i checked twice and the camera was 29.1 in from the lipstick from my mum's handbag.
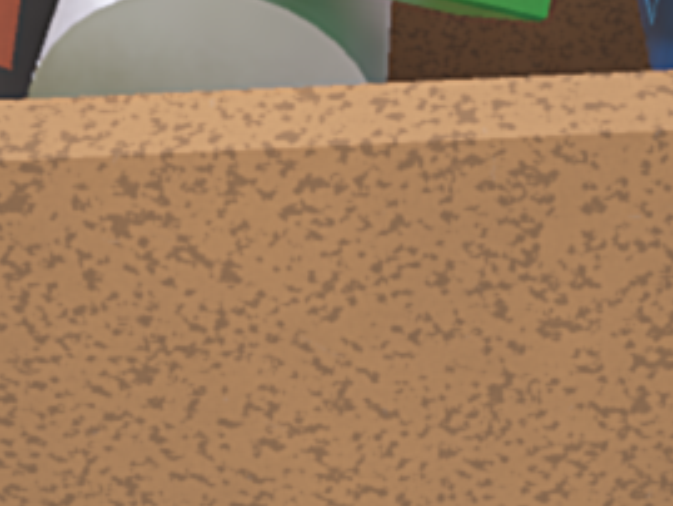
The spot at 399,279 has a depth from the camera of 7.9 in.
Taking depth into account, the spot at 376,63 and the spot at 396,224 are 5.6 in apart.
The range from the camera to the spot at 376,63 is 13.2 in.
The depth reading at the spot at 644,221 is 7.6 in.
